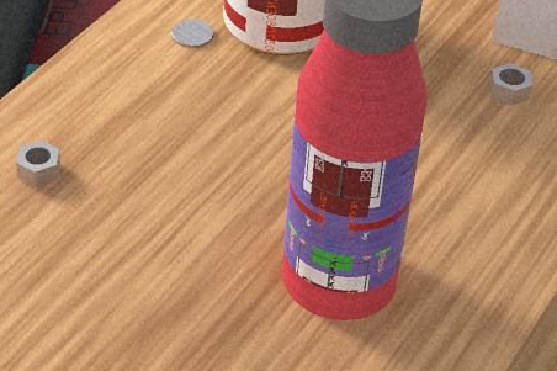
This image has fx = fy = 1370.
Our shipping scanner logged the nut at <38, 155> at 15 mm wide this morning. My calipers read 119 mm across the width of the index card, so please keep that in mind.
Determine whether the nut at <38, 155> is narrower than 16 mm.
Yes
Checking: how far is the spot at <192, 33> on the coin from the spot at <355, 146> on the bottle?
166 mm
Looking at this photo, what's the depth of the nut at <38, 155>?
487 mm
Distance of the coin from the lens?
542 mm
